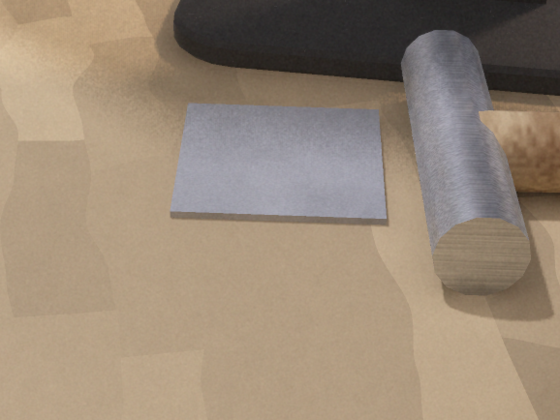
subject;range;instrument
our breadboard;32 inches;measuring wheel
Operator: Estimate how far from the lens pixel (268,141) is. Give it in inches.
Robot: 16.6 inches.
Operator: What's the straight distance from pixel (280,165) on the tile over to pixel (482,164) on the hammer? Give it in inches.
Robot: 2.8 inches.
